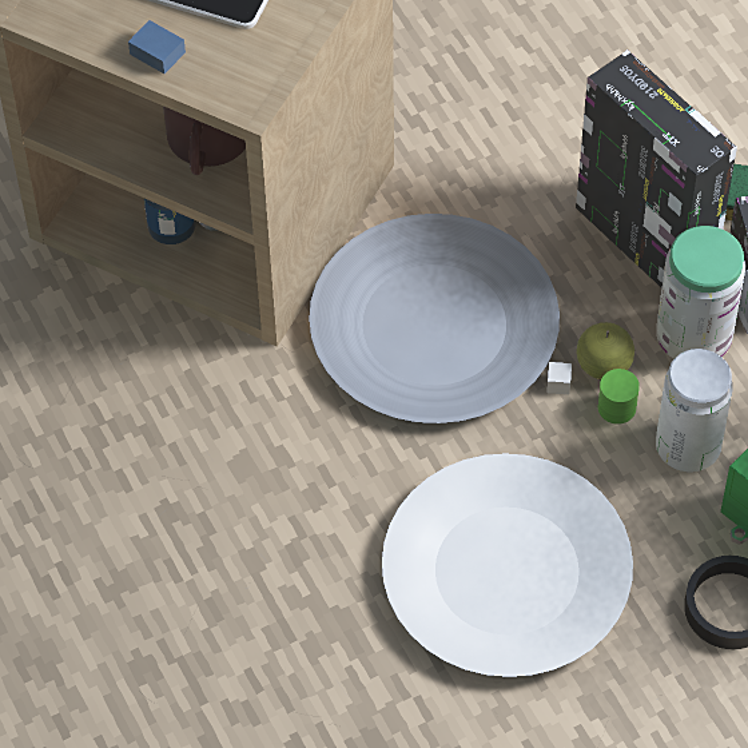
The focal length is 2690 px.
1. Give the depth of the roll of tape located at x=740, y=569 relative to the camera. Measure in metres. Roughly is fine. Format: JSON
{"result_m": 2.7}
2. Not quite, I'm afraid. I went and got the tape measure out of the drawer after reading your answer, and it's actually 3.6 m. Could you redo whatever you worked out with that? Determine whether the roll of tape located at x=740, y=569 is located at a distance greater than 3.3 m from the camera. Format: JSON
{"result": true}
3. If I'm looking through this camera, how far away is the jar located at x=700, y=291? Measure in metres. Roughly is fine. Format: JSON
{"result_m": 3.6}
